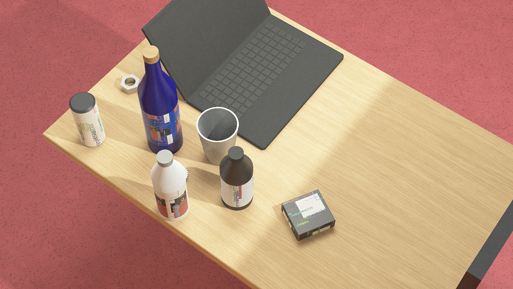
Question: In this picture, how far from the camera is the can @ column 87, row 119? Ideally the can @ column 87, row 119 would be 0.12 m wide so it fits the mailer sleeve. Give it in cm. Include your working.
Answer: Actual size ~ 5.2 cm
Opposite edges: (75, 123), (99, 115)
Size in pixels = sqrt((99 - 75)**2 + (123 - 115)**2) = 25 px
Focal length ~ 770 px
Depth = focal length * actual size / size in pixels = 770 * 5.2 / 25 = 160.2 cm
